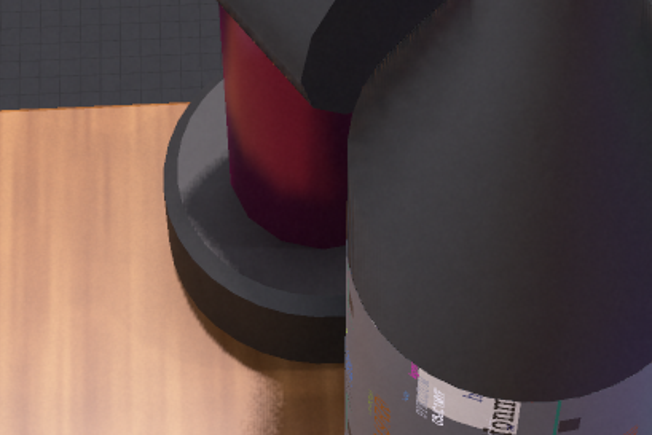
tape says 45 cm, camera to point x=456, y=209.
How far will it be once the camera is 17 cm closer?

28 cm.

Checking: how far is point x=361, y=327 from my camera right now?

About 50.7 cm.

